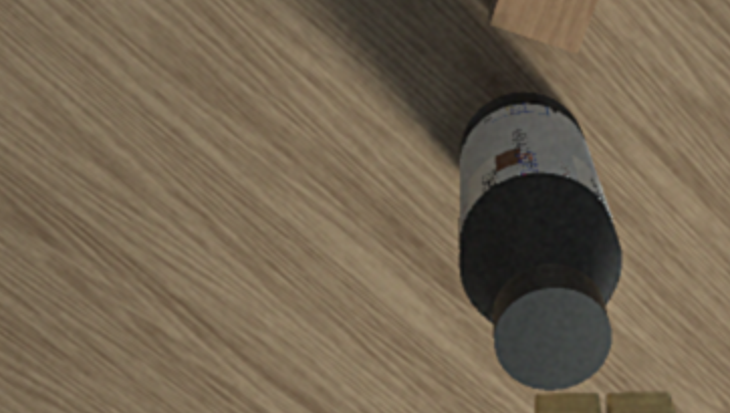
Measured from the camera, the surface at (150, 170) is 38 cm away.
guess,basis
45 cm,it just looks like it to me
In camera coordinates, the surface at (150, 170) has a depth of 38 cm.
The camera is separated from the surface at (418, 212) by 38 cm.
